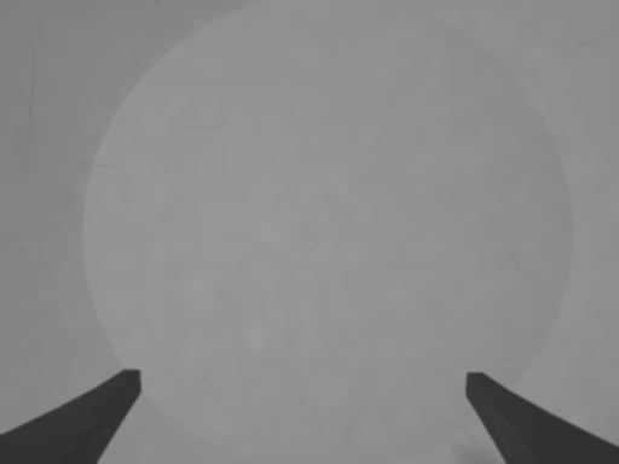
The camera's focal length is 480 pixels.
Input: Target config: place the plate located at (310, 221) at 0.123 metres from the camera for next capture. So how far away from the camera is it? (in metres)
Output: About 0.137 m.
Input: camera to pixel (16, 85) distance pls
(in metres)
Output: About 0.124 m.
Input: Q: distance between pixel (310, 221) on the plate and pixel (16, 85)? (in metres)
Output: About 0.085 m.
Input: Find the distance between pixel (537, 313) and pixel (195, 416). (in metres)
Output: About 0.108 m.
